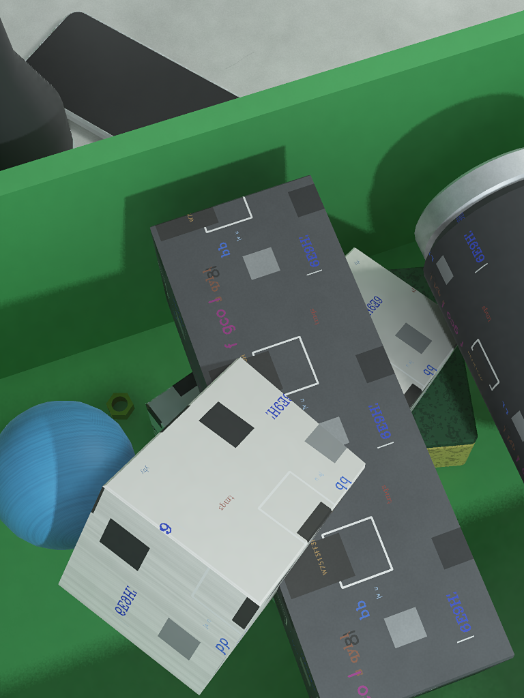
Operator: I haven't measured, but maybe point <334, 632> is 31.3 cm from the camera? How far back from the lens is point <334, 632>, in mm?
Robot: Approx. 412 mm
